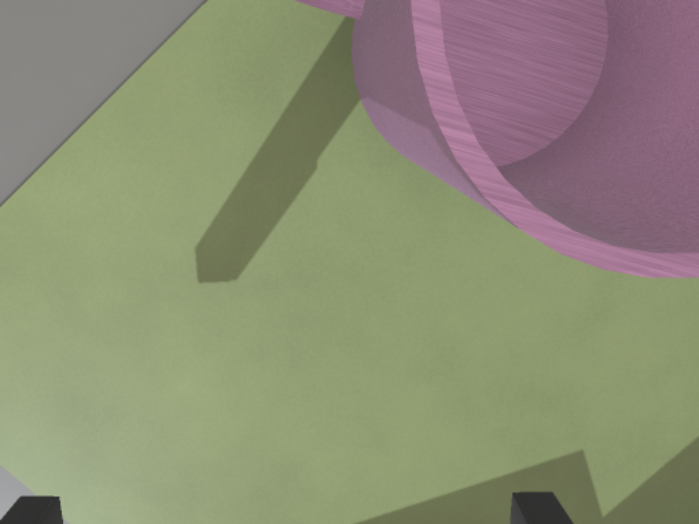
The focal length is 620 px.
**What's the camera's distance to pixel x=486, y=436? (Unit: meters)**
approx. 0.19 m

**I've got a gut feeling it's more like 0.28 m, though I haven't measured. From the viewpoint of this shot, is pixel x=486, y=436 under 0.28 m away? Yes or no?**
yes

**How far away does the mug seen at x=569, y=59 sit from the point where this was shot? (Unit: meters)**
approx. 0.15 m

